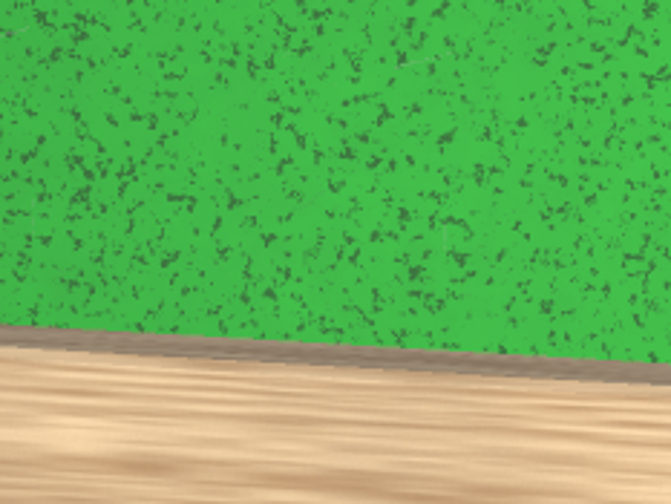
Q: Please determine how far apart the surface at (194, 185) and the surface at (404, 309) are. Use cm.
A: 22.7 centimeters
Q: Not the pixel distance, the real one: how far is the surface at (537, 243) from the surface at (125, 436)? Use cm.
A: 77.3 centimeters
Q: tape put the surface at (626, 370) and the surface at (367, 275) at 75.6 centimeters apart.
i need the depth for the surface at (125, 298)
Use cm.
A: 99.8 centimeters
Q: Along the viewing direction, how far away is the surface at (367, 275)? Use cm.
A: 97.2 centimeters
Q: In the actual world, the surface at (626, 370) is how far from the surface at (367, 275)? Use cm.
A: 75.6 centimeters
